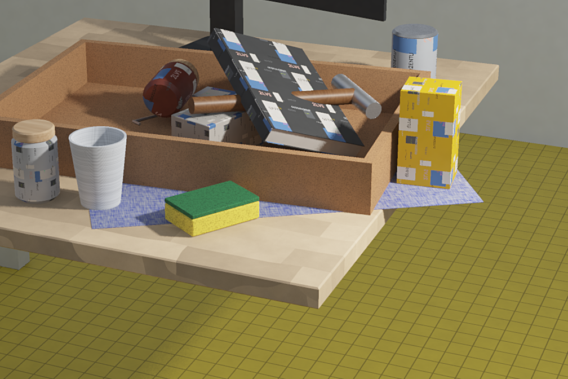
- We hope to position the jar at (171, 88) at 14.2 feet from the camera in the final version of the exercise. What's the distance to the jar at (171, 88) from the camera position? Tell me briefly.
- Roughly 7 feet.
